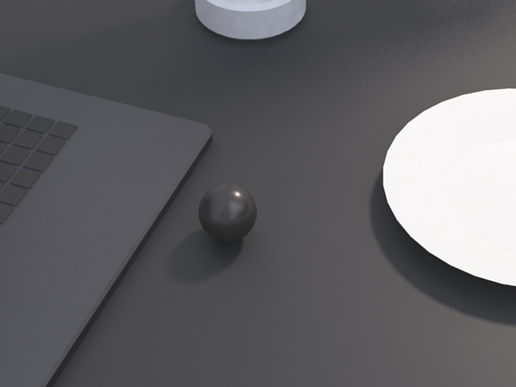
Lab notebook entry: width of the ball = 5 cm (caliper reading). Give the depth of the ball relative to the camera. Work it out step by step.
Physical size = 5.0 cm (as stated)
Opposite edges: (198, 212), (256, 212)
Size in the image = 256 - 198 = 58 px
Focal length ≈ 1360 px
Depth = focal length * physical size / size in the image = 1360 * 5.0 / 58 = 117.2 cm
